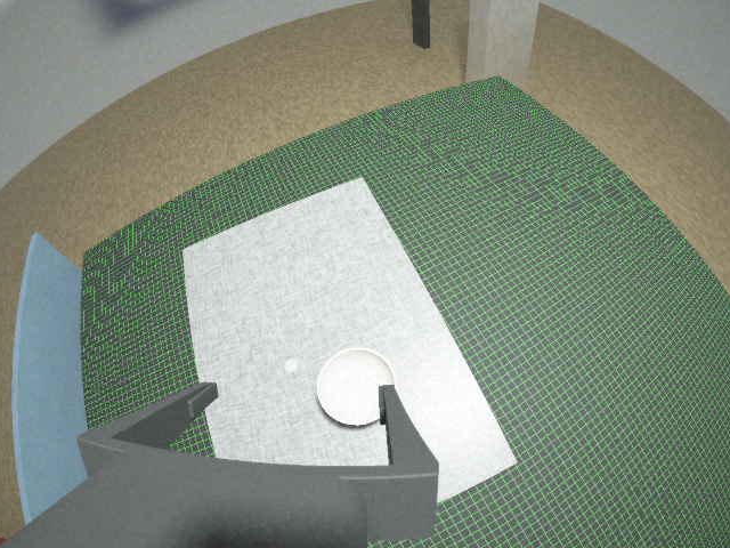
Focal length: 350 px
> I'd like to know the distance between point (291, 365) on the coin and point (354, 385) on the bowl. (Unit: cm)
~8.9 centimeters
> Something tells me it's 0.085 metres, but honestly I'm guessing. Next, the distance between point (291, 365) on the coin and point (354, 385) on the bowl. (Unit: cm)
~8.9 centimeters
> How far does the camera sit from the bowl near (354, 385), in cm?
~42.5 centimeters
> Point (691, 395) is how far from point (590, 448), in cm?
~20.6 centimeters
